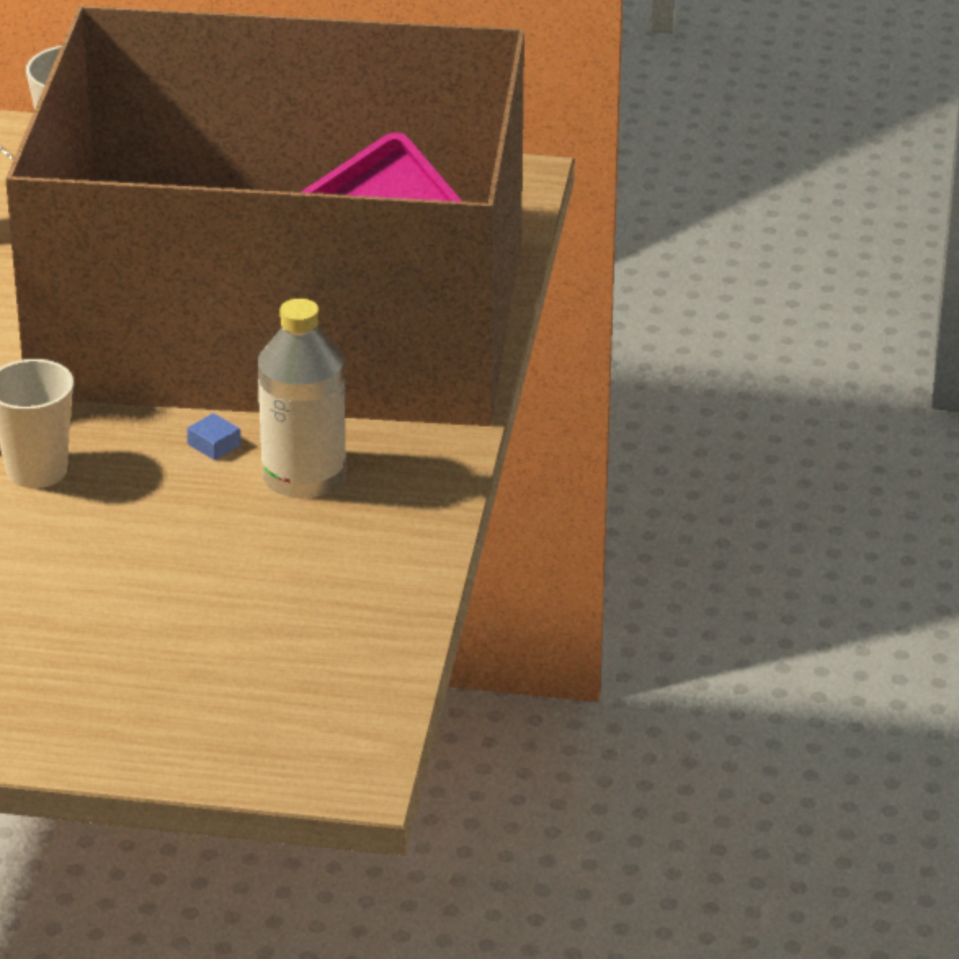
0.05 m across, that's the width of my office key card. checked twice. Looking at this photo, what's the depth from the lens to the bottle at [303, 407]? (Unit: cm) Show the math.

Physical size ≈ 6.7 cm
Edge pixels: (260, 399), (344, 397)
Apparent size = √((344 − 260)² + (399 − 397)²) = 84 px
Focal length ≈ 3270 px
Depth = focal length × physical size ÷ apparent size = 3270 × 6.7 ÷ 84 = 260.8 cm
